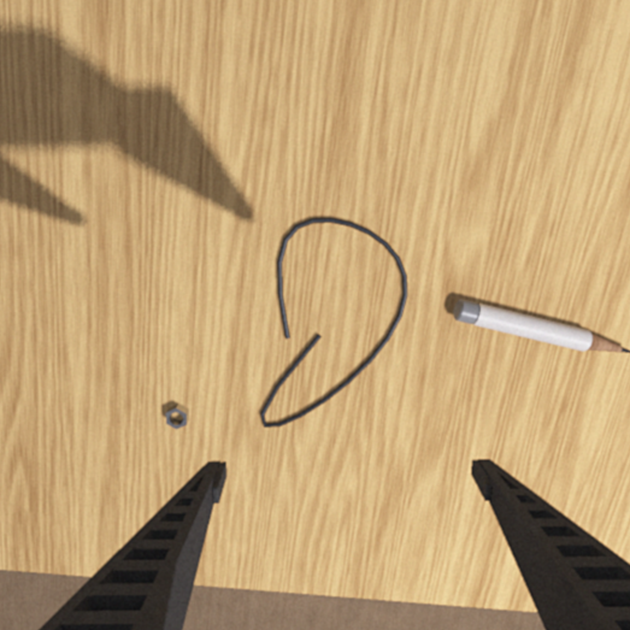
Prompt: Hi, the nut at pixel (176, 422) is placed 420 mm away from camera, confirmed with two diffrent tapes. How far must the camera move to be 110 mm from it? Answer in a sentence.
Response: It works out to 310 mm.

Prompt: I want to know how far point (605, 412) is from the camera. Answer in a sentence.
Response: The distance from the camera to point (605, 412) is 433 mm.

